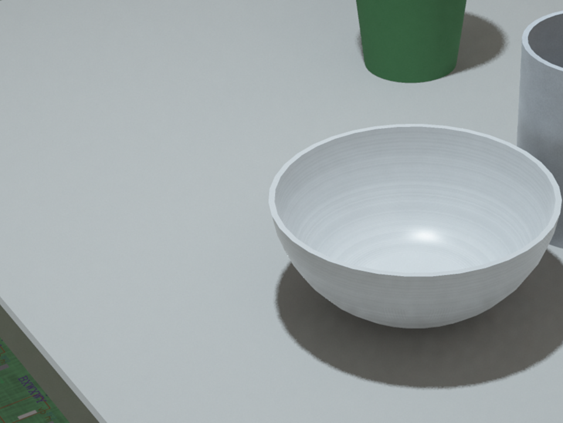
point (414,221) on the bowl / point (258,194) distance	10.1 cm
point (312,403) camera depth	75.8 cm
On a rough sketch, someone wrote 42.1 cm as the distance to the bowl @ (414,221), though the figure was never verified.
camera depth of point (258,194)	92 cm
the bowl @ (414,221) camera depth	86.7 cm
